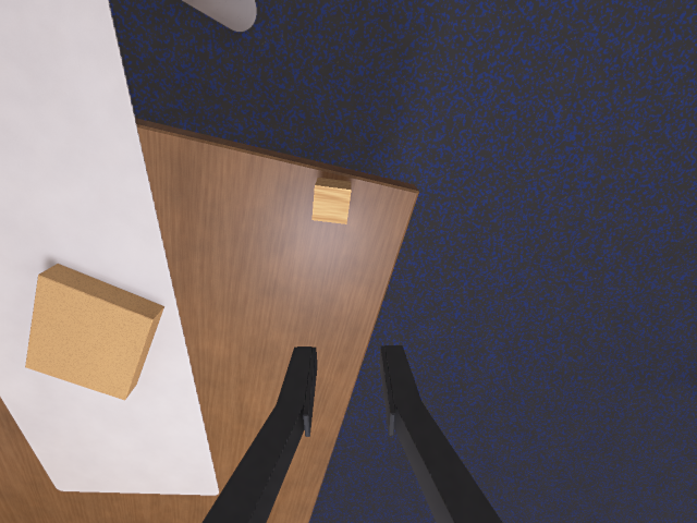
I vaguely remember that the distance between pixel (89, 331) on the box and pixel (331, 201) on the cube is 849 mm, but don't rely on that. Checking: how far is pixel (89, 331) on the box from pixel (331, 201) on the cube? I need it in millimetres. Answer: 278 mm.
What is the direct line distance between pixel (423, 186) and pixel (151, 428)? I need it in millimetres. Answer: 819 mm.
